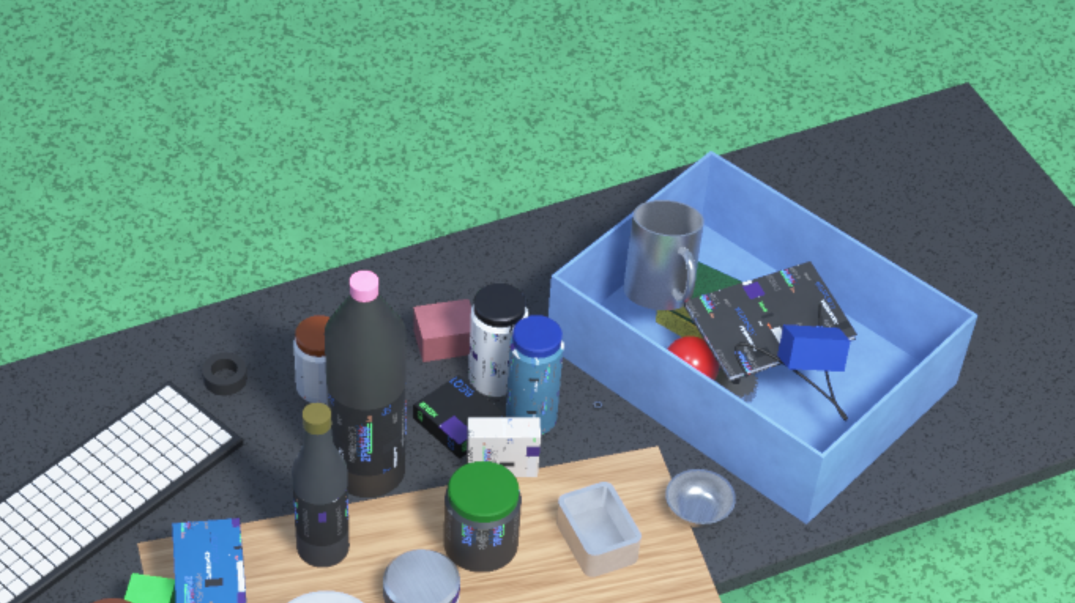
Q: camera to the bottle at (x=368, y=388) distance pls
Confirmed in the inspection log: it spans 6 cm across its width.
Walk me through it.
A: Real span = 6.0 cm, as given
Edges: (327, 384), (404, 384)
Span in the image = 404 - 327 = 77 px
Focal length ~ 2140 px
Depth = focal length * real span / span in the image = 2140 * 6.0 / 77 = 166.8 cm
